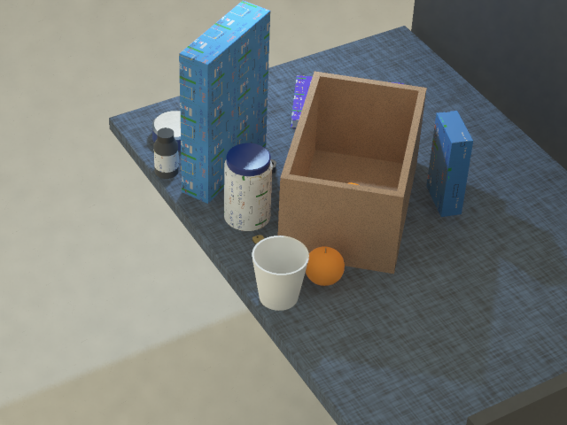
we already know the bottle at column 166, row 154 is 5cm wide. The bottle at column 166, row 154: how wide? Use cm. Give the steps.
Actual span ~ 5.0 cm (as stated)
No estimate is needed, so the answer is 5.0 cm.
